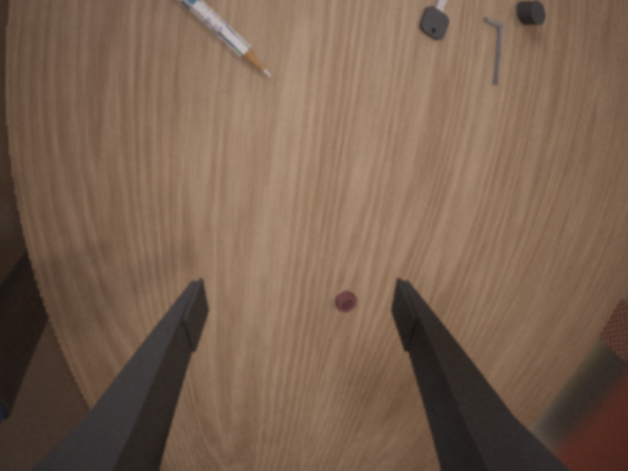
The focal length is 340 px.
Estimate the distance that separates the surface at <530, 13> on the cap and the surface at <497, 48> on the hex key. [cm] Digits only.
4.5
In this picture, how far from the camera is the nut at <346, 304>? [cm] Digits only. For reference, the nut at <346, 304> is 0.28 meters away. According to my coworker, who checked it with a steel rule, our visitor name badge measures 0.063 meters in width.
28
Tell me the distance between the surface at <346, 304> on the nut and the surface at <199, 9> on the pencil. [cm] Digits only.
24.1
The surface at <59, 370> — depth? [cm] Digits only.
57.2
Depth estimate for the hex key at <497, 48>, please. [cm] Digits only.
20.9
